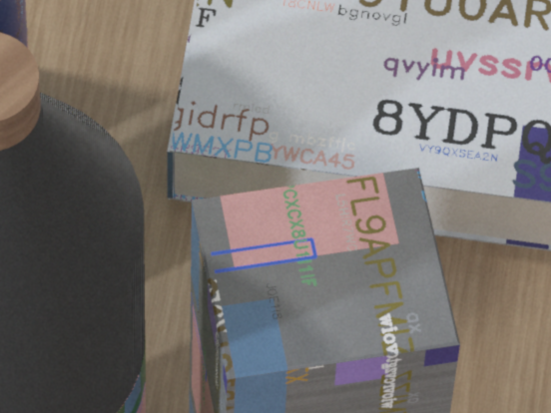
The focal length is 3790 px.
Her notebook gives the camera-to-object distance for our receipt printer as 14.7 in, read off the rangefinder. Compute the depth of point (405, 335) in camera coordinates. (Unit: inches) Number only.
45.7
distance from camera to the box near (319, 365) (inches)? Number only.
45.5
